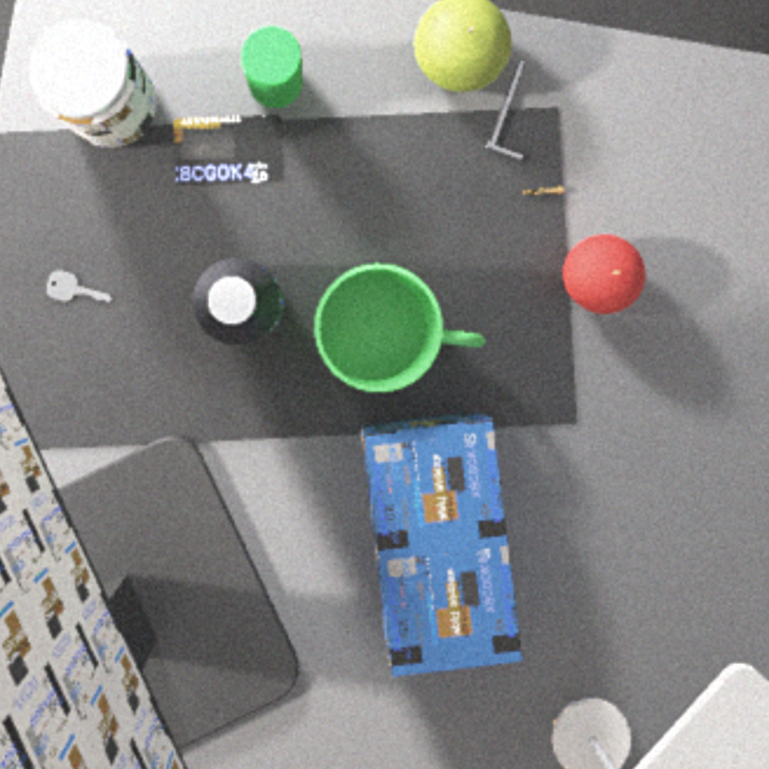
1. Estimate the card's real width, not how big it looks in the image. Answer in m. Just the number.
0.051
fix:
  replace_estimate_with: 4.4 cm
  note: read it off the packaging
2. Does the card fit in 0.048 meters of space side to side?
yes
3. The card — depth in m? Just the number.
0.746
